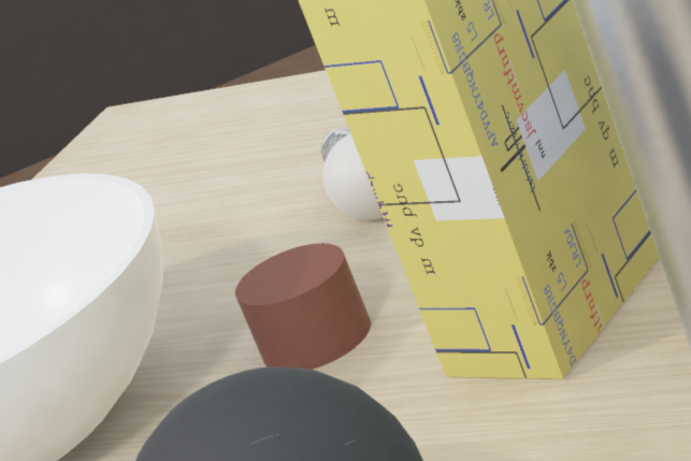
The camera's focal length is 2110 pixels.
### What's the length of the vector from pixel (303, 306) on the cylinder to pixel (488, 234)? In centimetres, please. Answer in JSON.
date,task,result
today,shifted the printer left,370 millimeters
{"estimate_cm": 7.8}

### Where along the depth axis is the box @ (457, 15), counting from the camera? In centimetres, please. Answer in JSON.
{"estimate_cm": 49.5}

